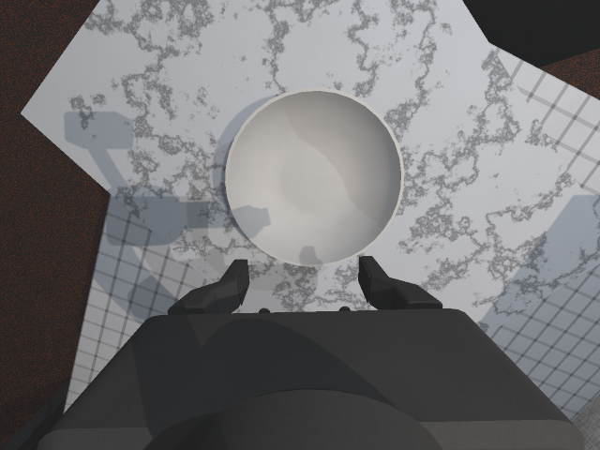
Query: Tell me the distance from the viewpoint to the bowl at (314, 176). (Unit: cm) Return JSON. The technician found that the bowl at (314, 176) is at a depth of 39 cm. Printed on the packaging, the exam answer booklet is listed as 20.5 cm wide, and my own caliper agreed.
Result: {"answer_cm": 39}
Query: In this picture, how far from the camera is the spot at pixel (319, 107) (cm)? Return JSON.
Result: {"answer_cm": 33.9}
